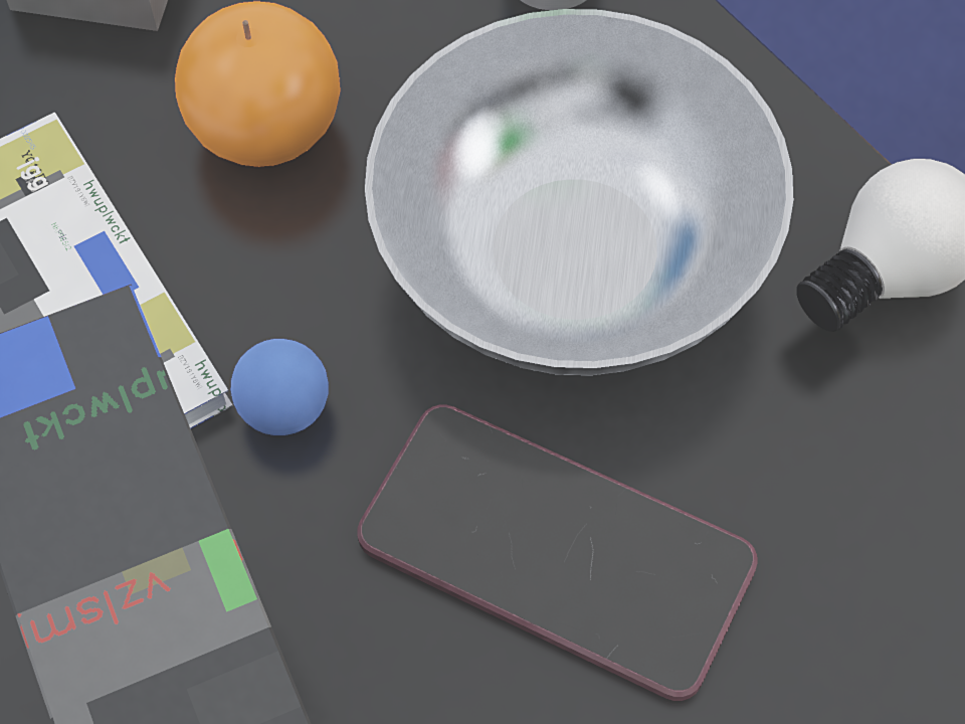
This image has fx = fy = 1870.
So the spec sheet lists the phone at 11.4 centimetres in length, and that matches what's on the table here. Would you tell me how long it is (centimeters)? It's 11.4 cm long.
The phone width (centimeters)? 5.6 cm
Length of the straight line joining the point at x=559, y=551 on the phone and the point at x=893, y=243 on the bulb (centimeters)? 14.2 cm
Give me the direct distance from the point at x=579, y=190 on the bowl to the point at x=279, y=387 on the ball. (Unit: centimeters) 13.1 cm
